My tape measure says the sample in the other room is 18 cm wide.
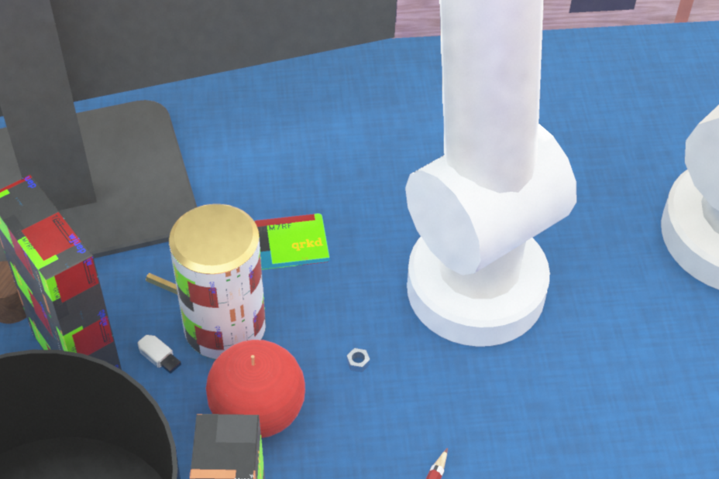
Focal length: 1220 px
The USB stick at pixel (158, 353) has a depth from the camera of 96.2 cm.
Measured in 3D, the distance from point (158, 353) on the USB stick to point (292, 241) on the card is 15.9 cm.
